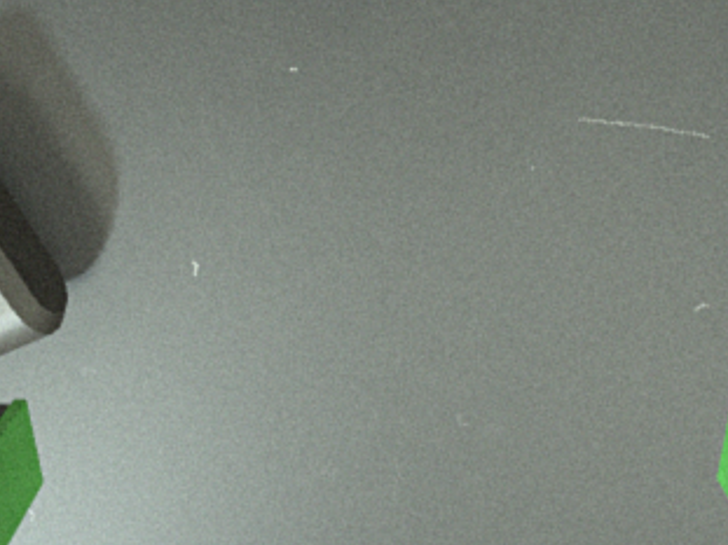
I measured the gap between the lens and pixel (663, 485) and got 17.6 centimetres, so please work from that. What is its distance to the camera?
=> 17.6 centimetres
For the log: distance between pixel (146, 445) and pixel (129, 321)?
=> approx. 2.8 centimetres
